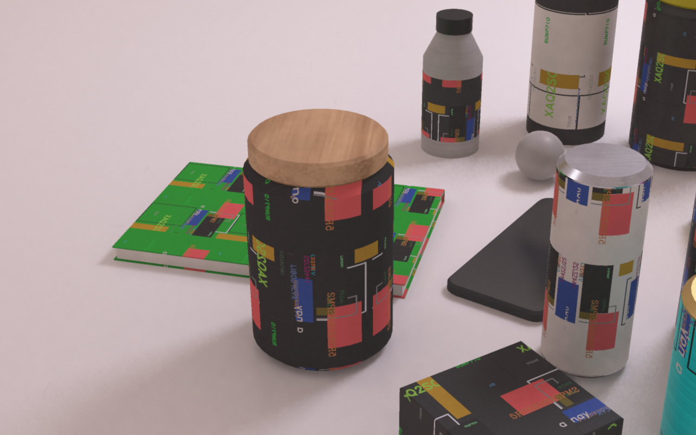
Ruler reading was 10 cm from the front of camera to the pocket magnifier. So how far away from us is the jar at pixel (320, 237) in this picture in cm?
61

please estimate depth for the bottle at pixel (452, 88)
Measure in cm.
90

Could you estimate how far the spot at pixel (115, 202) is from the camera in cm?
86

